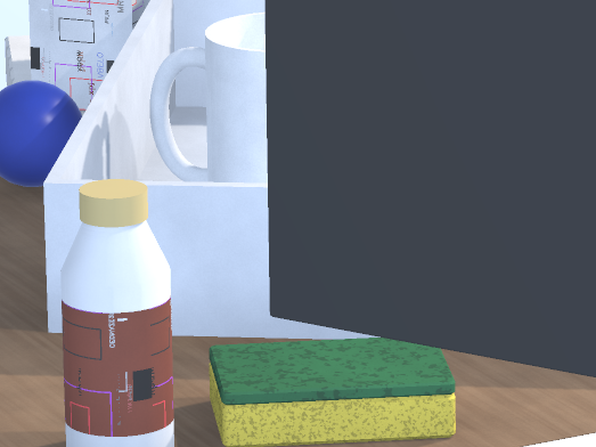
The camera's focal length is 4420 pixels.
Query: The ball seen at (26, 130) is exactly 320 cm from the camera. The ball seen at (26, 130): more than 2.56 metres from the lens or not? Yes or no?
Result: Yes
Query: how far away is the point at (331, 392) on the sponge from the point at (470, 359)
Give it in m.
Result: Straight line: 0.19 metres.
